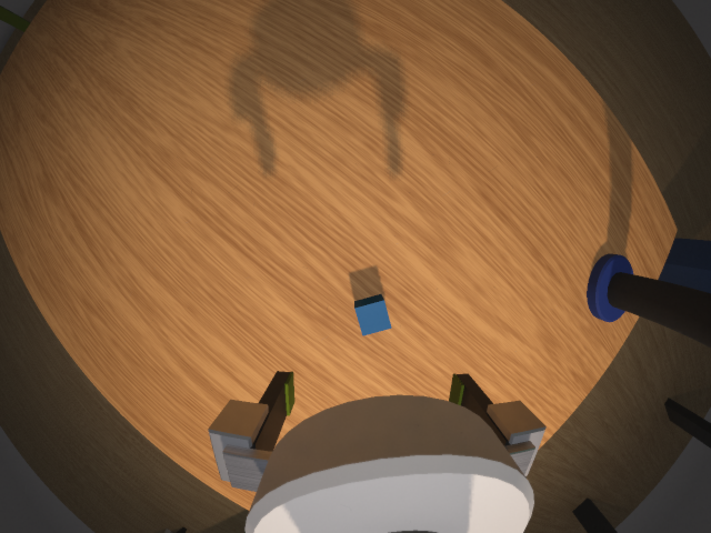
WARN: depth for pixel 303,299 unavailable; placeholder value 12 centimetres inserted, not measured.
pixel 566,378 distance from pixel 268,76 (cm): 52
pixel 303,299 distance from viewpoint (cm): 29
